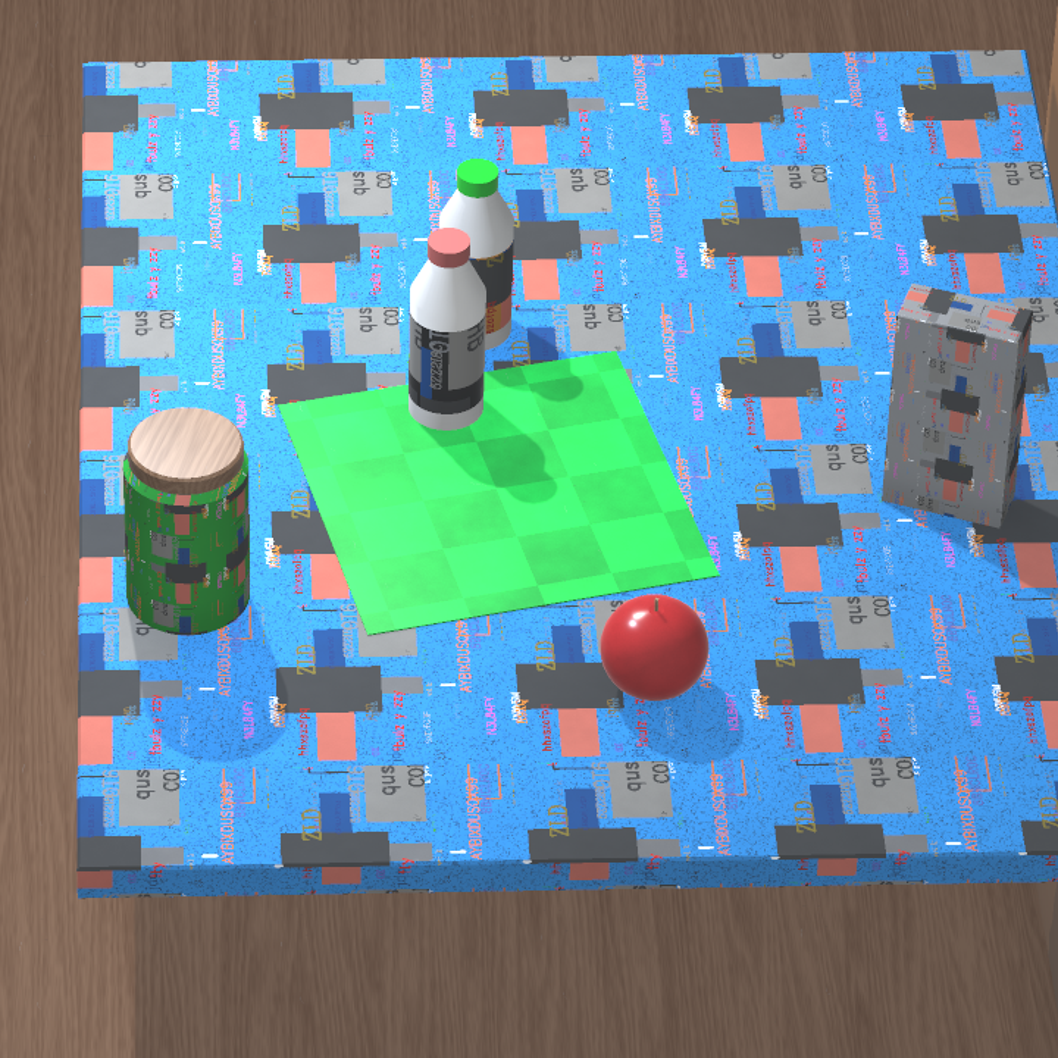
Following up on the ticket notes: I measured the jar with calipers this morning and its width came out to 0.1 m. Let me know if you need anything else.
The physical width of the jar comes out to 0.1 m.
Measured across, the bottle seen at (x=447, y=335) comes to 0.06 m.
